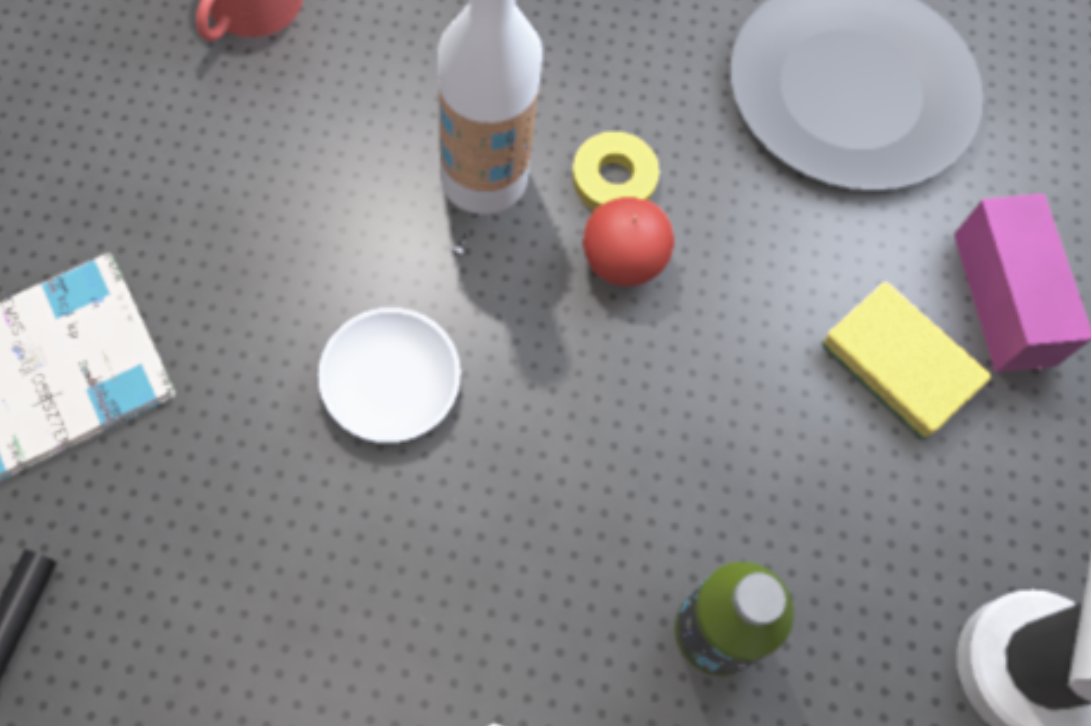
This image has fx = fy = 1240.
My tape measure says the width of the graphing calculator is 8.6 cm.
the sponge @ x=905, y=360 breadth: 7.4 cm
